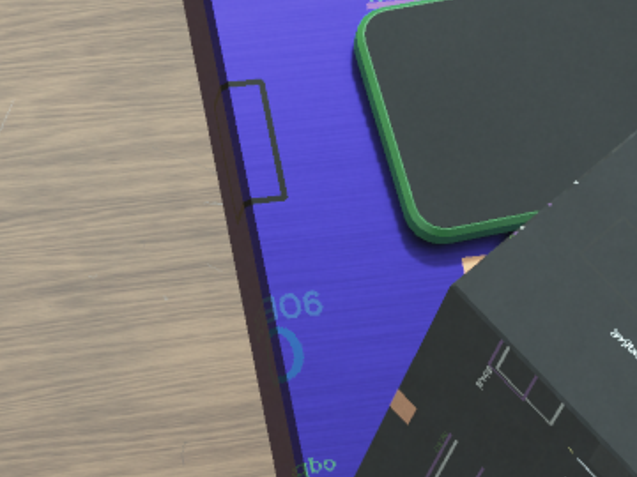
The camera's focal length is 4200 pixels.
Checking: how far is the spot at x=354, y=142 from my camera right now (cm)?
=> 116.5 centimetres
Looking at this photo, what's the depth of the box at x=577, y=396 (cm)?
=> 94.1 centimetres
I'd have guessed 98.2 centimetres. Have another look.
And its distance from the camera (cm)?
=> 94.1 centimetres
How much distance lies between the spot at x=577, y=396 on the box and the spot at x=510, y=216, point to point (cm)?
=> 21.8 centimetres
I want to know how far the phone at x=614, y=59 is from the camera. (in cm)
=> 118 centimetres
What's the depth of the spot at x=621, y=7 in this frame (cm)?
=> 118.6 centimetres
